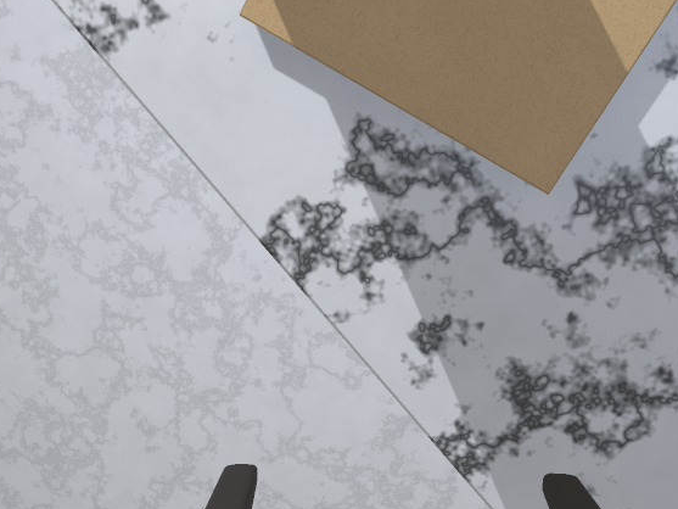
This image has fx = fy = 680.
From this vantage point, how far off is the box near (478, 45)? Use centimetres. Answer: 26.5 cm
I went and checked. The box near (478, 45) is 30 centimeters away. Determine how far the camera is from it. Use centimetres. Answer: 30 cm
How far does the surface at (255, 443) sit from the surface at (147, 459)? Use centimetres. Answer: 22.9 cm
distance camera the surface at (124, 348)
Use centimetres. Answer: 133 cm
